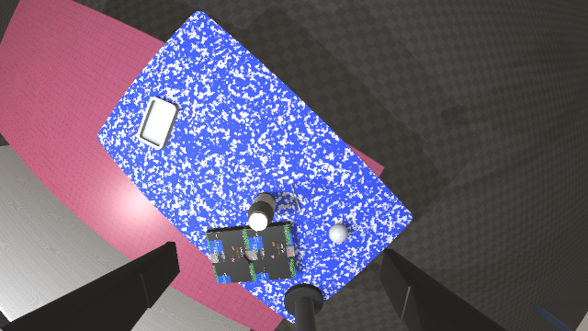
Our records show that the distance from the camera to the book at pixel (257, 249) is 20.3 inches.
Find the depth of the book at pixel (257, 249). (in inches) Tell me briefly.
According to the information above, 20.3 inches.
